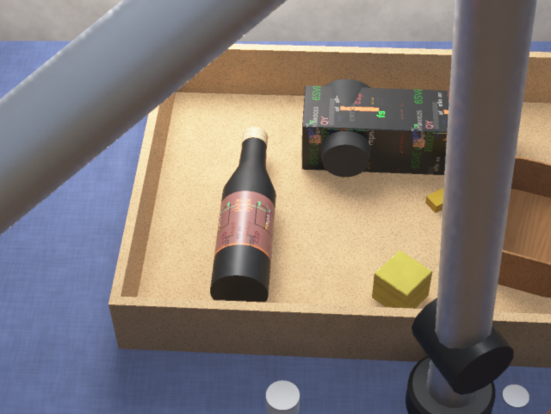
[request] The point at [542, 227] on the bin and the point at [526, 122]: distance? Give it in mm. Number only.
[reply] 172
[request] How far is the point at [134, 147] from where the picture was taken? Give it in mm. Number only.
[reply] 1210
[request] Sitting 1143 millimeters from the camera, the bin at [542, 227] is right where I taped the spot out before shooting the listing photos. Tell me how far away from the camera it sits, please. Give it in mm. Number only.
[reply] 1143
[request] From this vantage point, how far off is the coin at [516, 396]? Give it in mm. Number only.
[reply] 999
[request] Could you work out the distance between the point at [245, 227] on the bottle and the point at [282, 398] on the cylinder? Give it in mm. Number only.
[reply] 194
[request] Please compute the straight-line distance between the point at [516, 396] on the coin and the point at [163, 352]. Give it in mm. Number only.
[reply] 362
